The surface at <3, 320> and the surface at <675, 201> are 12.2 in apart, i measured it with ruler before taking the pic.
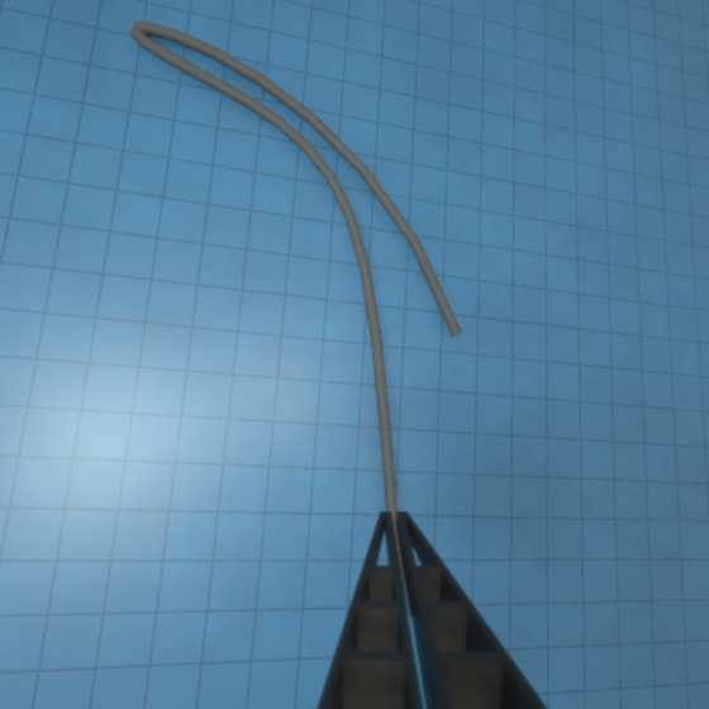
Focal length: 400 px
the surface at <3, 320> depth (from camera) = 5.7 in.
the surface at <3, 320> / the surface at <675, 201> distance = 12.2 in.
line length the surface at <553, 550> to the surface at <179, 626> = 6 in.
